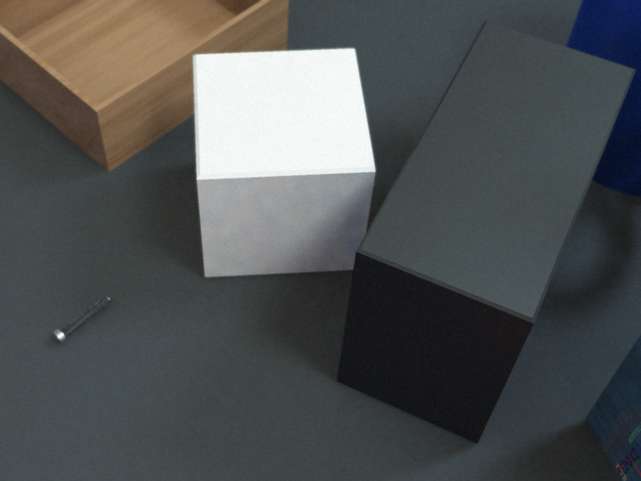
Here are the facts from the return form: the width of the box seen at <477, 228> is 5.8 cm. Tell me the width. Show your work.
Physical size ≈ 5.8 cm, as given
Answer: 5.8 cm
